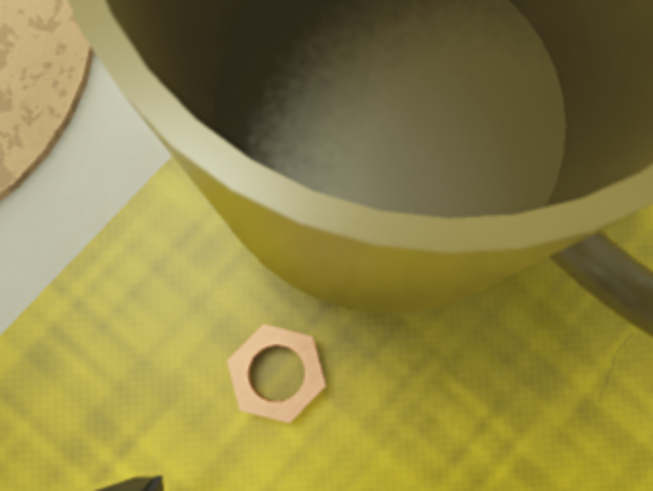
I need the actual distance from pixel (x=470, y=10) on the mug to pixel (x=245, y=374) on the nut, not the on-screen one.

8.4 cm

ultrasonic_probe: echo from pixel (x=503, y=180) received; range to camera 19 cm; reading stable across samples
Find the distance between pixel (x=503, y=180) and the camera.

19 cm from the camera.

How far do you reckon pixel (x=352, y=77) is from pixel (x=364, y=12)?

Straight line: 1.4 cm.

